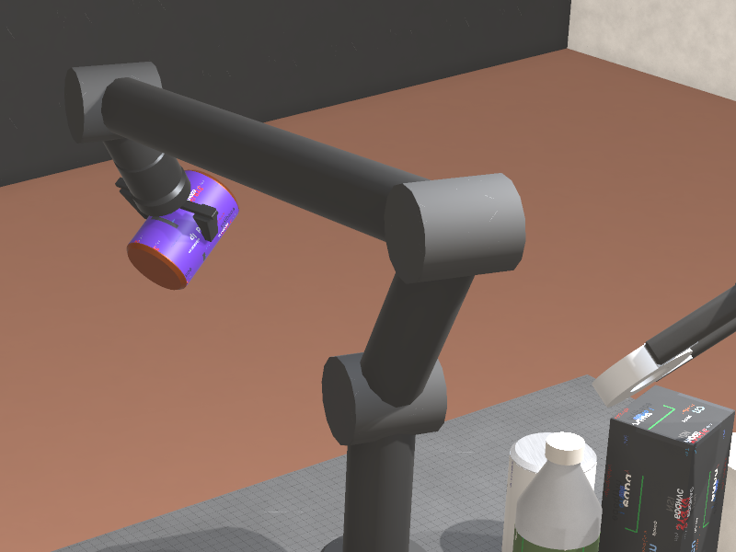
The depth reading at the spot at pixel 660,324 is 4.31 m.
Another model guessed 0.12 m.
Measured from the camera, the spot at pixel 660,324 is 4.31 m away.
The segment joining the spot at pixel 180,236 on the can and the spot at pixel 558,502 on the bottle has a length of 0.64 m.
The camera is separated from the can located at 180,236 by 2 m.
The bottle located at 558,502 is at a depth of 1.5 m.
